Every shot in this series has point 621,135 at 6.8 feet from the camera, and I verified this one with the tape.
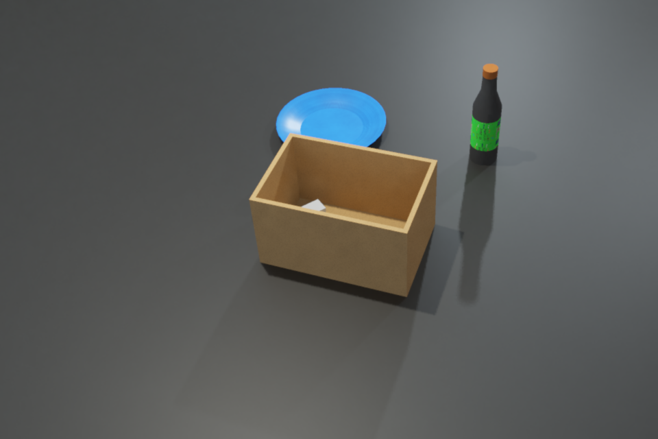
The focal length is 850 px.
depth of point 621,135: 6.8 feet
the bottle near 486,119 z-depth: 6.3 feet
